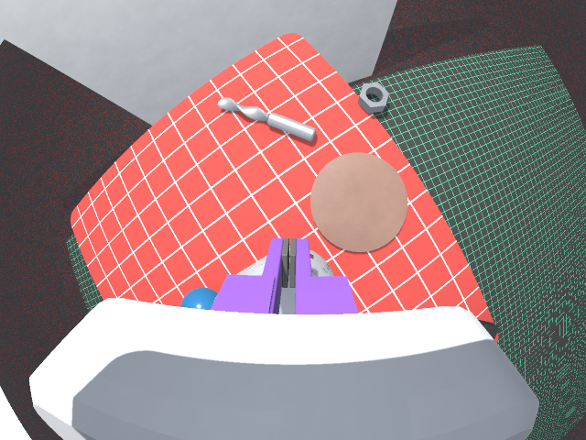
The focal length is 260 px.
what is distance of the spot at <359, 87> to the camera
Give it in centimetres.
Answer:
22.8 cm
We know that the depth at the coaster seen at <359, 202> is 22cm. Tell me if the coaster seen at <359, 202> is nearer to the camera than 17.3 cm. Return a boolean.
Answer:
False
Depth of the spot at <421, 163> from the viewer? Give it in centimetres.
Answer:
22 cm
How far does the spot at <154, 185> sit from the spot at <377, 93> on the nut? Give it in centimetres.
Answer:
24.3 cm
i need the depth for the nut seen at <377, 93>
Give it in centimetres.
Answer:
21.8 cm
